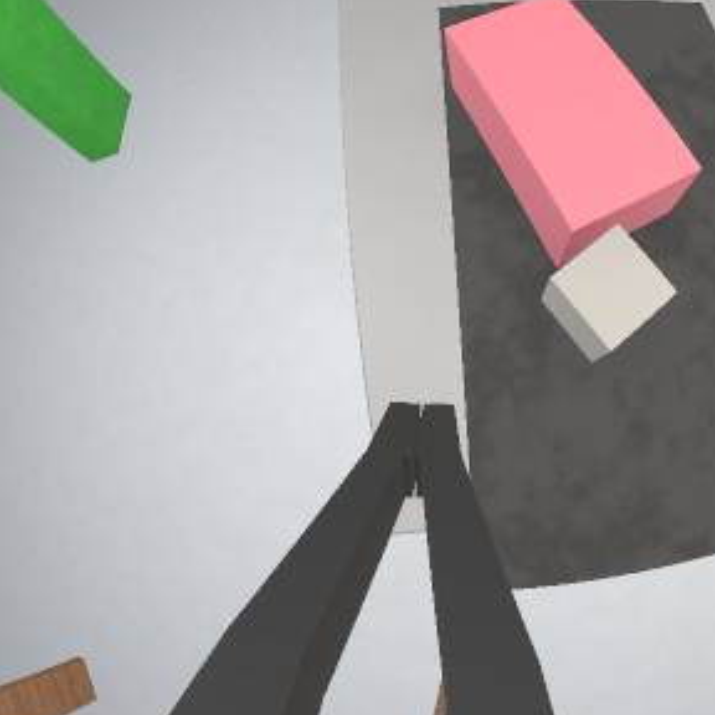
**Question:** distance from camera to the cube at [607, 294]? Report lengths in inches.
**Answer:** 9.2

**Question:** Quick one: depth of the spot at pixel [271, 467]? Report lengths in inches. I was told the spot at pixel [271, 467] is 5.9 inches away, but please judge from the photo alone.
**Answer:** 48.7

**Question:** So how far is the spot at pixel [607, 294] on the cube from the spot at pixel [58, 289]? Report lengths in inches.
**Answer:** 71.7

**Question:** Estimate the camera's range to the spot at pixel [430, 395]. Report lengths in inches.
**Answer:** 12.1

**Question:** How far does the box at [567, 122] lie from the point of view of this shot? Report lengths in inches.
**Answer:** 9.3

